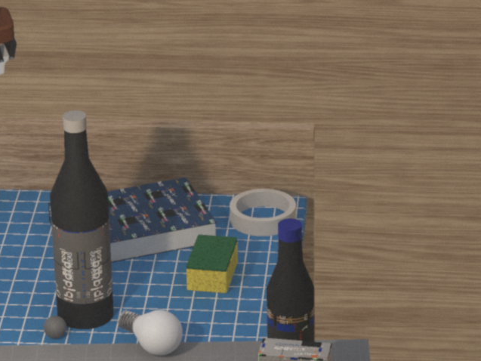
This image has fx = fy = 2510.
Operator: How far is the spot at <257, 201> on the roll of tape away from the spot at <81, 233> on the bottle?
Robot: approx 0.42 m
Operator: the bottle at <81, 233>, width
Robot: Close to 0.08 m.
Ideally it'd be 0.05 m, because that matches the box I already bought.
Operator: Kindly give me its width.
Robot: 0.08 m, roughly.
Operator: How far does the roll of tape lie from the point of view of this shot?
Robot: I'd estimate 3.6 m.
